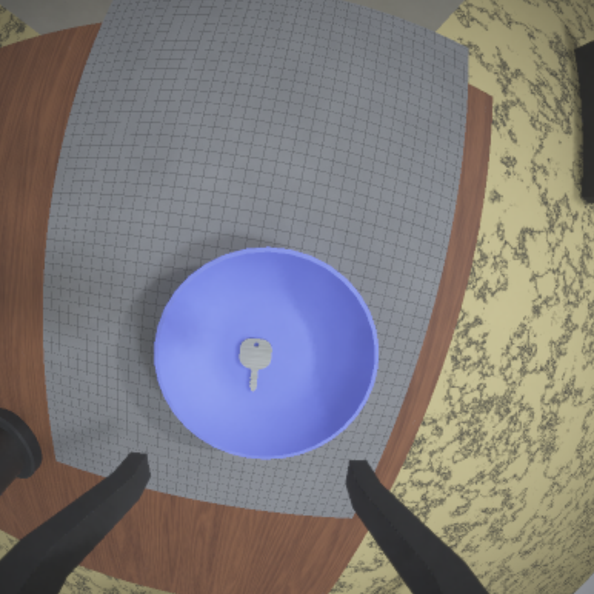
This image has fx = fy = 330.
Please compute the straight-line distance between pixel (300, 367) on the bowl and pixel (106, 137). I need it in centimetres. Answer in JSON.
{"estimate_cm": 25.5}
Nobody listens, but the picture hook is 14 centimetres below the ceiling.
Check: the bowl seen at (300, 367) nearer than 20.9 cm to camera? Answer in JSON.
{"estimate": false}
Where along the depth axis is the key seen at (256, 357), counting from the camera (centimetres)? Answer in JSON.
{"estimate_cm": 25.5}
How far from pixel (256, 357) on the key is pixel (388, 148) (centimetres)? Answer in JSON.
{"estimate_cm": 20.3}
